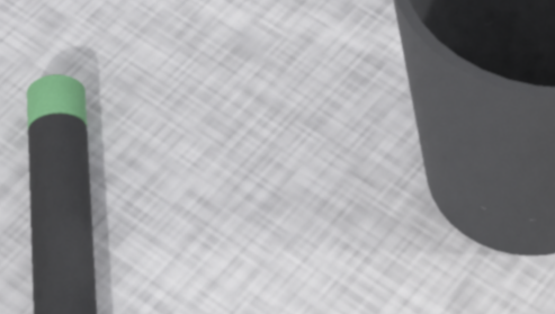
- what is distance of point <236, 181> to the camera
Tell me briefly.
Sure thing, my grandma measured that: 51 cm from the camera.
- Depth: 51 cm.
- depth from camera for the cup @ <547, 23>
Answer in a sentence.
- The depth is 50 cm.
